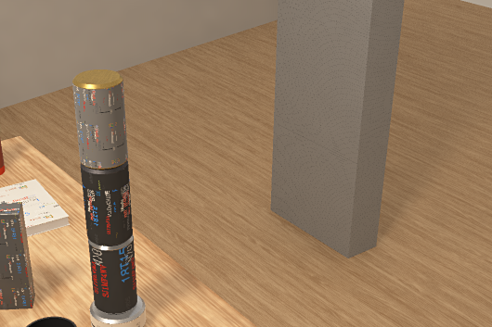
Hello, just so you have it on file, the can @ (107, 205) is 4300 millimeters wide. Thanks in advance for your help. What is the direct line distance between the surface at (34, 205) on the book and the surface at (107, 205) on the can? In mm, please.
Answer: ~472 millimeters
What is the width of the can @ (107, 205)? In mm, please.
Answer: That 4300 millimeters doesn't fit this picture. I'd estimate 63 millimeters.
